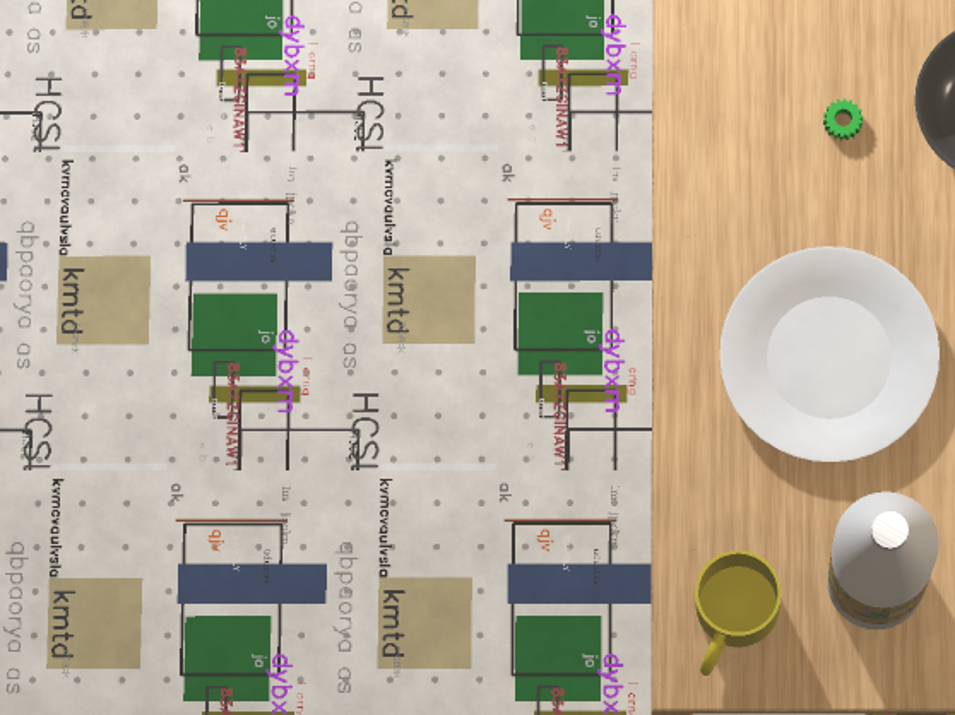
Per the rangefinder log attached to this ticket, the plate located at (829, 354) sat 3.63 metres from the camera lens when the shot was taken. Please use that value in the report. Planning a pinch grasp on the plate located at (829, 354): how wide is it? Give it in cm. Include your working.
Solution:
Depth = 363.0 cm (from the question)
Edge pixels: (721, 354), (938, 354)
Span in the image = 938 - 721 = 217 px
Focal length ≈ 3880 px
Actual span = depth · span in the image / focal length = 363.0 · 217 / 3880 = 20.3 cm
